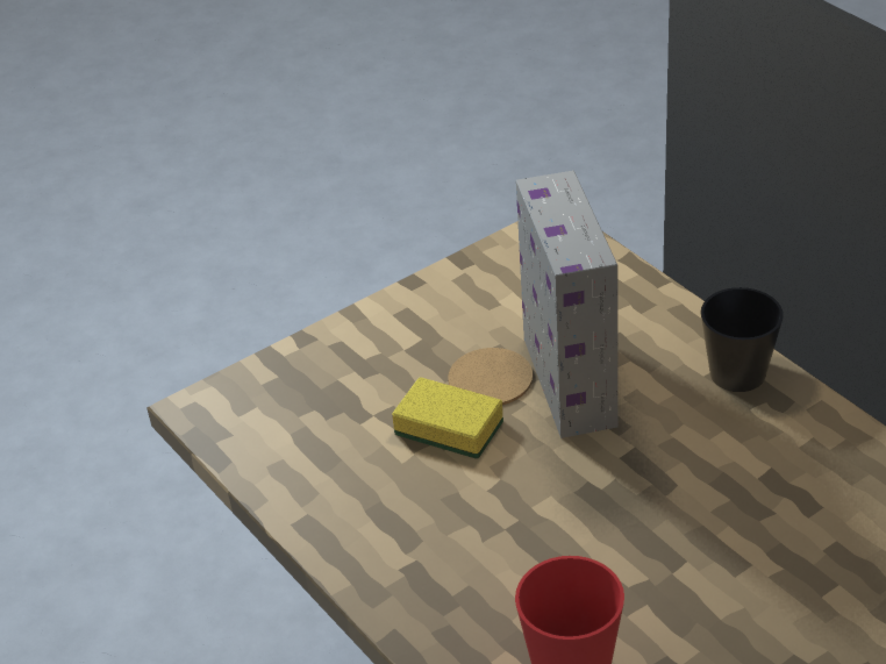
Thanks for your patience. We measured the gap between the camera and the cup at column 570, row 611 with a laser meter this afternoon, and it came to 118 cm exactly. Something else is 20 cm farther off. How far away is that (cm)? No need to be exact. 138 cm
